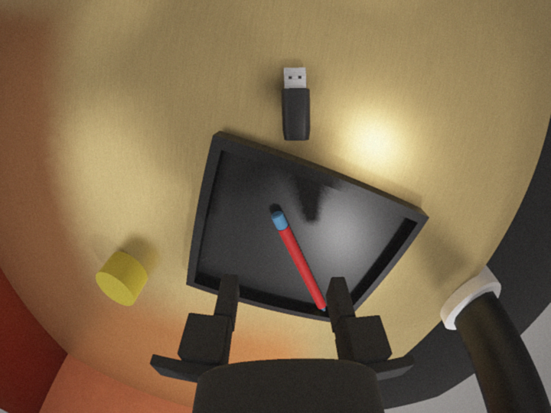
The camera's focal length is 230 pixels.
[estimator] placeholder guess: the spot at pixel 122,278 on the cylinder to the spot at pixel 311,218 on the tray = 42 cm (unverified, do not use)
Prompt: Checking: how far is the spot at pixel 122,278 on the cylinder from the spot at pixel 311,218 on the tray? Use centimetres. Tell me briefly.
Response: Estimated: 17 cm.

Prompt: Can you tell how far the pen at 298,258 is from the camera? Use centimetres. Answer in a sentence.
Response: I'd estimate 16 cm.

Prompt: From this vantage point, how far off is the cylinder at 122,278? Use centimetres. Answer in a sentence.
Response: It's about 17 cm away.

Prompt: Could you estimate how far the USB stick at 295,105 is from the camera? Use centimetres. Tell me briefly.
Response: About 12 cm from the camera.

